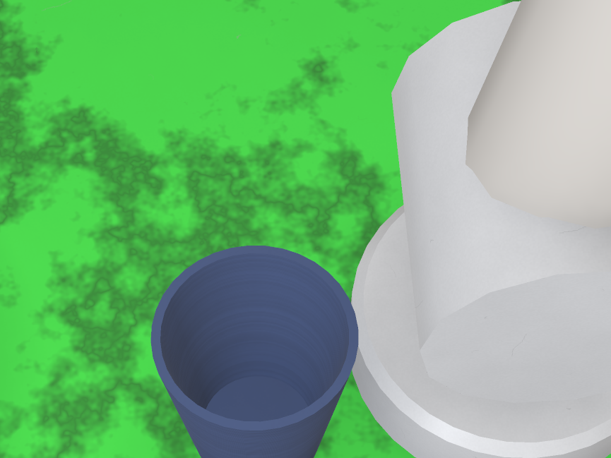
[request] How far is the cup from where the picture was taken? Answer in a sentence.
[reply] It's about 51.6 centimeters away.
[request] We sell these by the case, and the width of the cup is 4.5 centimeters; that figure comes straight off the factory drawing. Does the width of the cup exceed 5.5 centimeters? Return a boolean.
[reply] False
